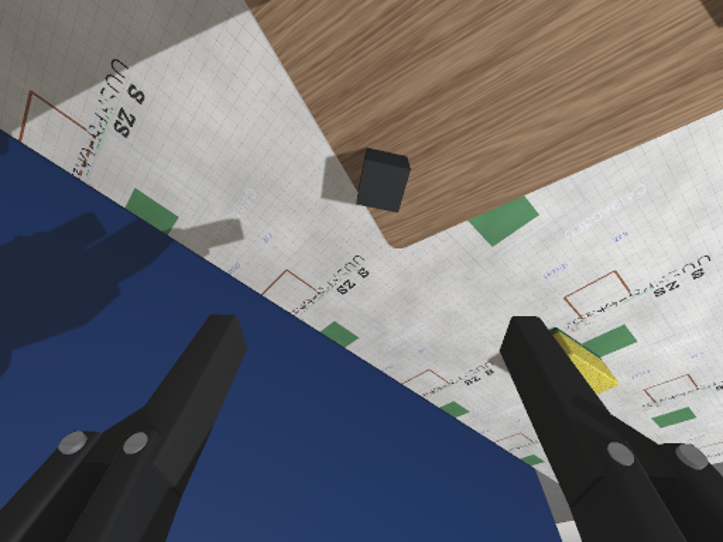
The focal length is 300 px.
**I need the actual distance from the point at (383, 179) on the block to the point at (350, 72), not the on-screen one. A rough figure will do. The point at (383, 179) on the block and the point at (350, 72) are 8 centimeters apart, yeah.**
8 centimeters

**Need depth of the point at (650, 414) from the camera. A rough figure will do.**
Around 47 centimeters

